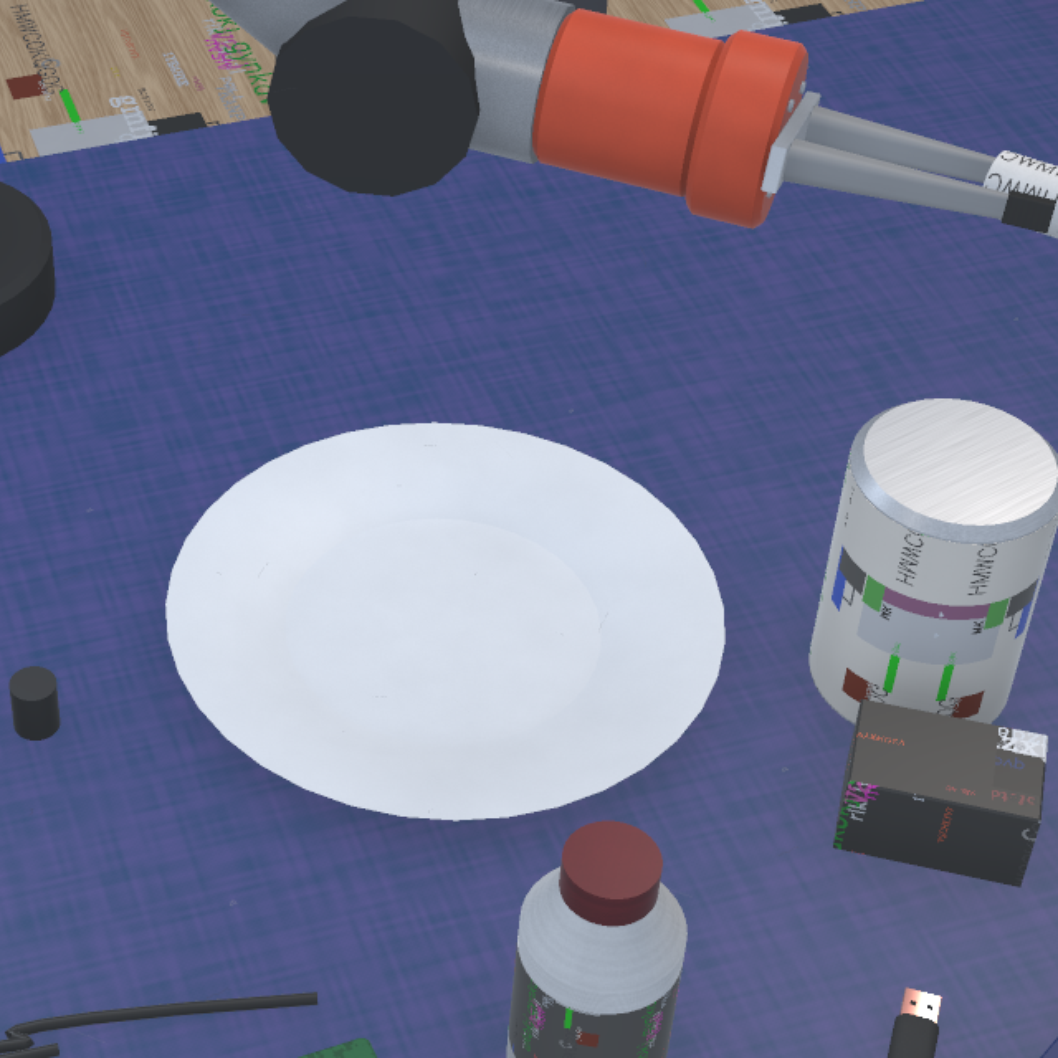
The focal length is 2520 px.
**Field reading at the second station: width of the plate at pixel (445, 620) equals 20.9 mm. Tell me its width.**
I think there's been a mix-up: it looks like 20.9 centimeters, not 20.9 mm.

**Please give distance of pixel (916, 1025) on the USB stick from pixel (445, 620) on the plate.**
24 centimeters.

